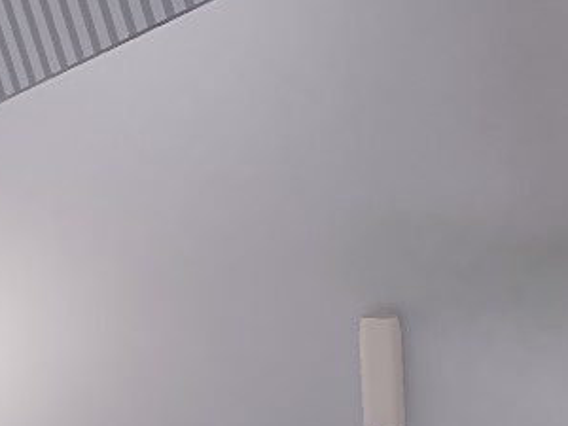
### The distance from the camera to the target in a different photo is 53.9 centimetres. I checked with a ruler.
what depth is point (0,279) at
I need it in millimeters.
283 mm.

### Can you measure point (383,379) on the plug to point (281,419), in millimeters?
43 mm.

